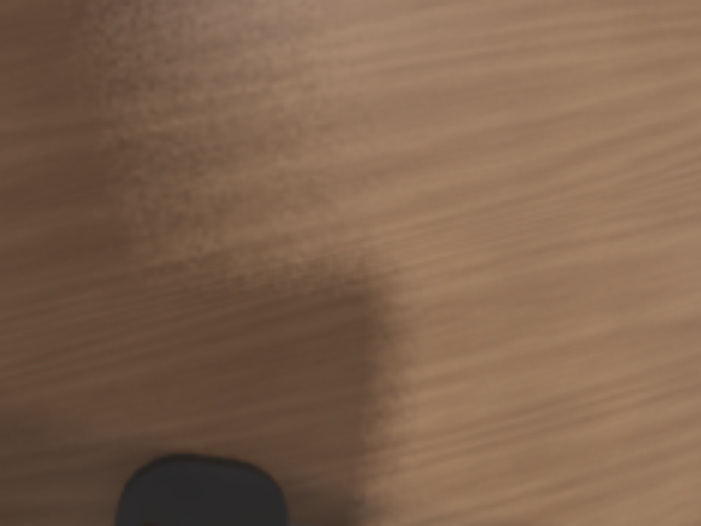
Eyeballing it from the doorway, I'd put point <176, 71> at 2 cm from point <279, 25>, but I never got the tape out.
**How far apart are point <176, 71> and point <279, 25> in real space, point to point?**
Roughly 1.5 cm.

